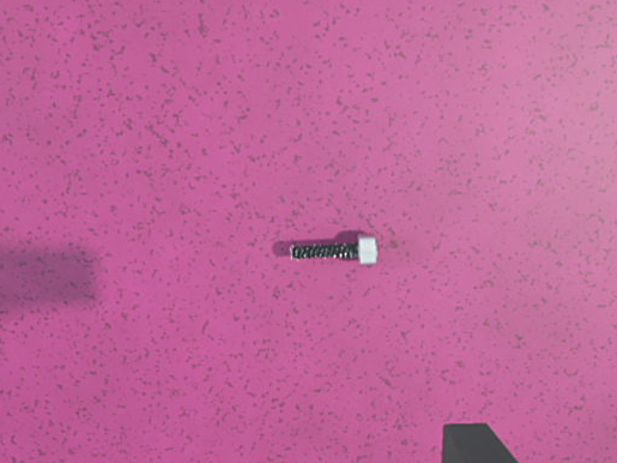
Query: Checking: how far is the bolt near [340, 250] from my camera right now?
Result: 0.211 m
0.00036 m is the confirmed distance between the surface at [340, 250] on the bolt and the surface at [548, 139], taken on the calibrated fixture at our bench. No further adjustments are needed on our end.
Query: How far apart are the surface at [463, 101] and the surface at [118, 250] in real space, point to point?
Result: 0.133 m
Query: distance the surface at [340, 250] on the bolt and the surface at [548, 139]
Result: It looks closer to 0.081 m, so I'd double-check that 0.00036 m.
